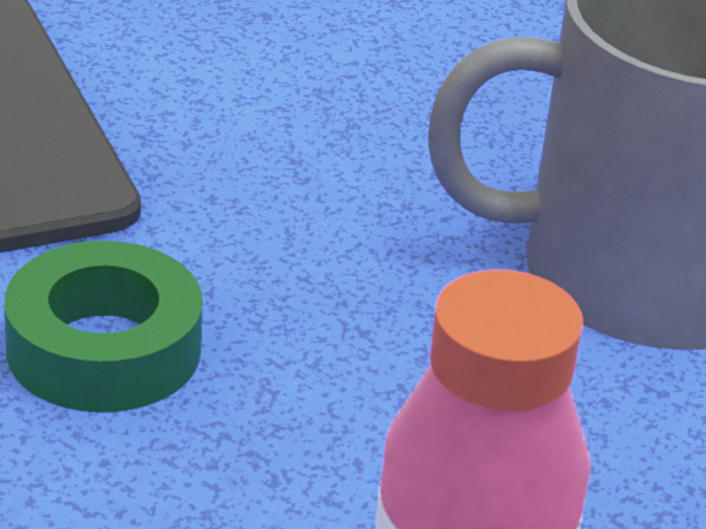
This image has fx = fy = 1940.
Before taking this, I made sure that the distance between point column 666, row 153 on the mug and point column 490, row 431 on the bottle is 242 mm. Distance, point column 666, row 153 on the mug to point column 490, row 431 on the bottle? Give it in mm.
242 mm
